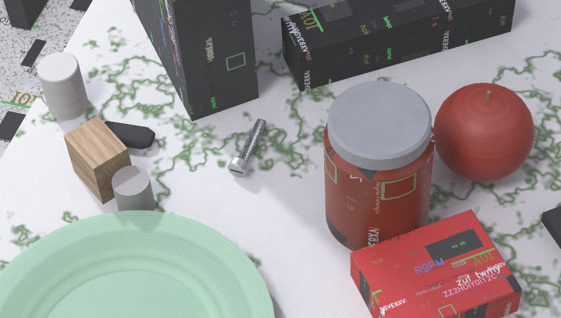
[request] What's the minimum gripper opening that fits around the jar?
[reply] 7 cm.
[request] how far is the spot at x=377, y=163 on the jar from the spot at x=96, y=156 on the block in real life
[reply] 21 cm.
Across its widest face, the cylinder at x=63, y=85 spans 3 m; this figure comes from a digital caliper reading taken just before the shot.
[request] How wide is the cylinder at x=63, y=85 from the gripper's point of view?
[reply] That 3 m doesn't fit this picture. I'd estimate 3 cm.
